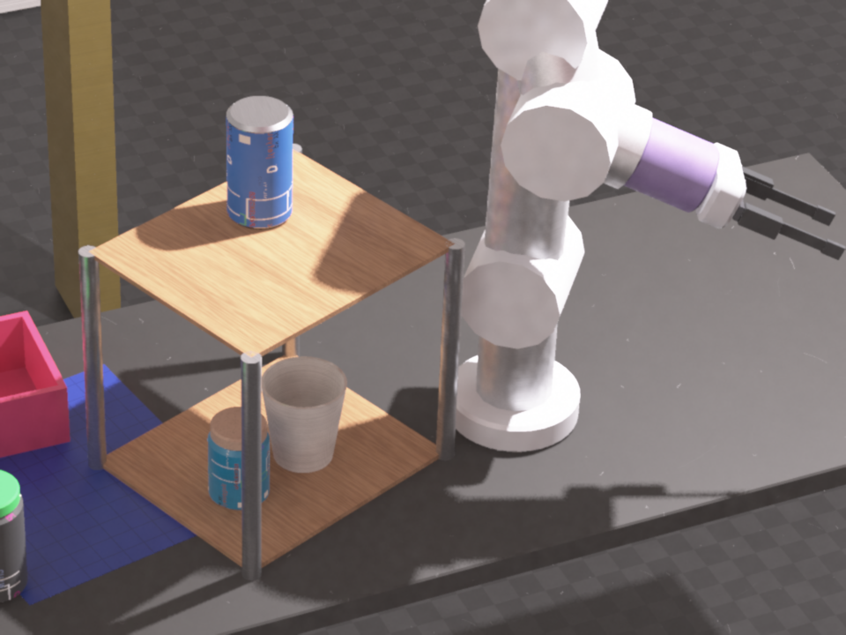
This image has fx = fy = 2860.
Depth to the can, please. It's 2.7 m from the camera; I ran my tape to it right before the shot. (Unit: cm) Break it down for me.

Depth = 270.0 cm (given)
No estimate is needed, so the answer is 270.0 cm.
